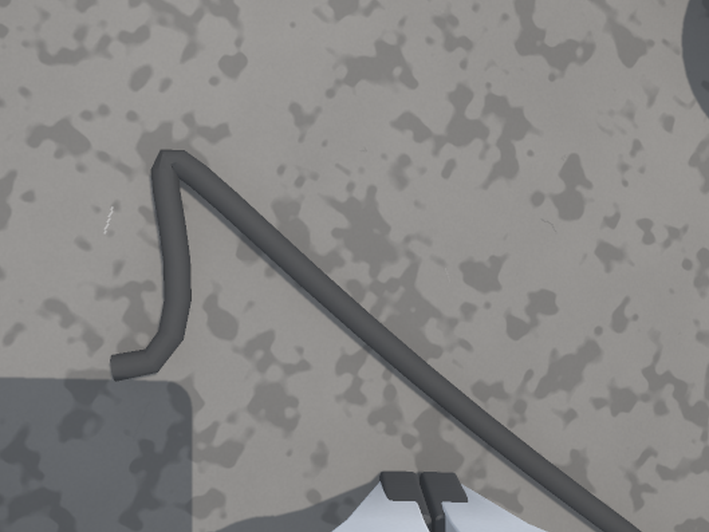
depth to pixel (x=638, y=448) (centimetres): 17
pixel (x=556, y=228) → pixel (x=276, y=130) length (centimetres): 8
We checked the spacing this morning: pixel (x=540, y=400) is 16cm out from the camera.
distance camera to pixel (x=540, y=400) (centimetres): 16
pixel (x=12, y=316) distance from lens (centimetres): 13
